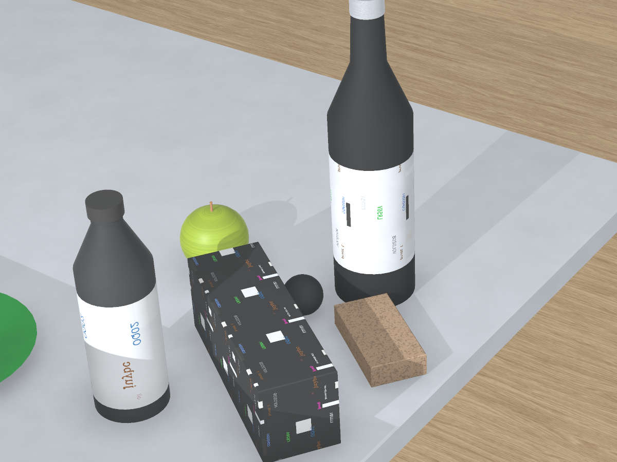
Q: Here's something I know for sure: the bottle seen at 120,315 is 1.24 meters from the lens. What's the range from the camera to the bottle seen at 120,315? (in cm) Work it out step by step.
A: Depth ≈ 124.0 cm (your figure)
Answer: 124.0 cm
